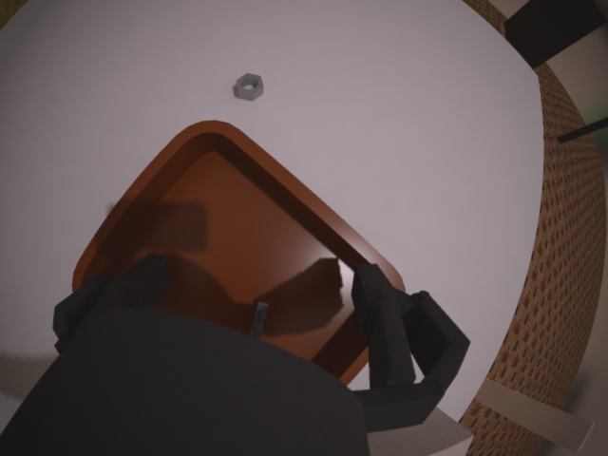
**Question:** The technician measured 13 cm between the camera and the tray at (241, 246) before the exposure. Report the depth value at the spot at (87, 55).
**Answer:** 12.1 cm.

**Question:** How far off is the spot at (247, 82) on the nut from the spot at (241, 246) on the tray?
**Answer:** 10.4 cm.

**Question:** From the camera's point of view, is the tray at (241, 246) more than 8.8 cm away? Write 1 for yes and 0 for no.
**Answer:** 1

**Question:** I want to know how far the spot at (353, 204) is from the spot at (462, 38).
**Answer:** 27 cm.

